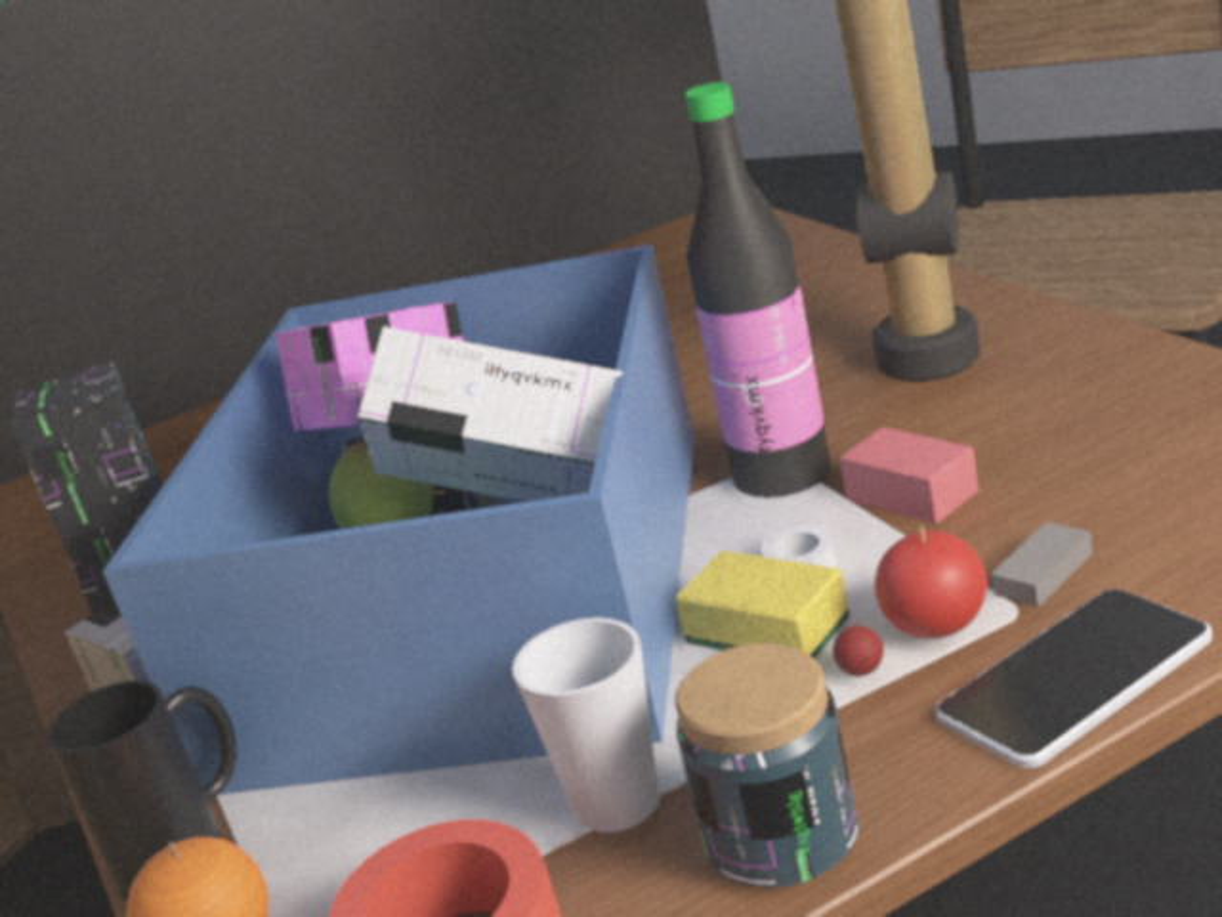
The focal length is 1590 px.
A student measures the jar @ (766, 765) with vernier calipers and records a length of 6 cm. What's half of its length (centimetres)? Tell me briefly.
That comes to 3 cm.
